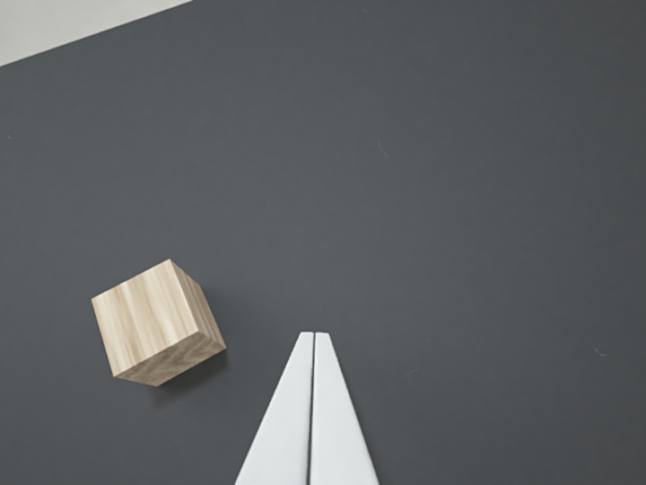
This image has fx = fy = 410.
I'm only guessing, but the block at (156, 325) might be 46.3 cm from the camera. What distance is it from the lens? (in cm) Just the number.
16.5
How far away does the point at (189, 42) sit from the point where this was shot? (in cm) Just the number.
28.8
